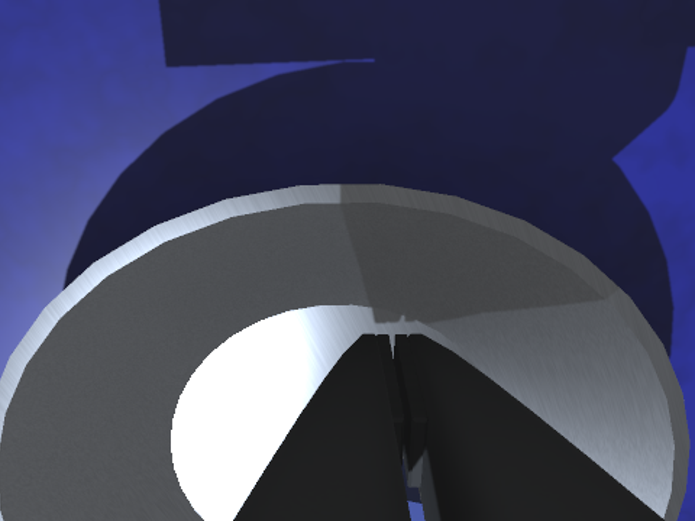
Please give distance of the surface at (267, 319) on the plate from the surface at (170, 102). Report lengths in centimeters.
It's about 5 centimeters.
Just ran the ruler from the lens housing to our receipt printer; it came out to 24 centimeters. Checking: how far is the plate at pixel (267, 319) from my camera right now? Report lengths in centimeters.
11 centimeters from the camera.
